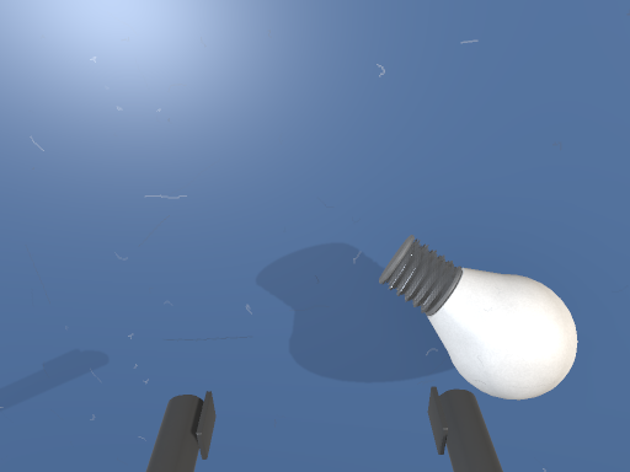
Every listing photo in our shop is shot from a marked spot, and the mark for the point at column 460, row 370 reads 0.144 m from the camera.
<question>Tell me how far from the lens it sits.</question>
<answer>0.144 m.</answer>
